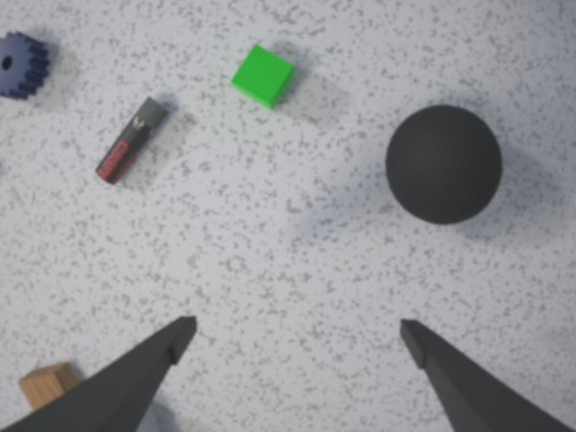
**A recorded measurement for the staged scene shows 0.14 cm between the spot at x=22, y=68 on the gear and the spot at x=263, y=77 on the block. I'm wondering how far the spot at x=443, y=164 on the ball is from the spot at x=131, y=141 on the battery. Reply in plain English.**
0.15 metres

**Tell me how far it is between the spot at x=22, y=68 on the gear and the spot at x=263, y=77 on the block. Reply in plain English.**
Roughly 0.14 metres. The 0.14 cm figure must have the wrong number or unit.

